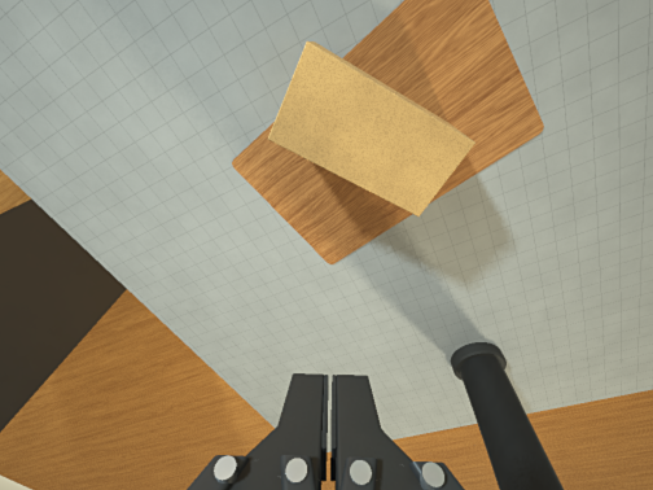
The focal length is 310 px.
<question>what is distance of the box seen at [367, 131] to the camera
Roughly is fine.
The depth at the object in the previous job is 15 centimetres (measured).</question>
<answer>Around 28 centimetres</answer>
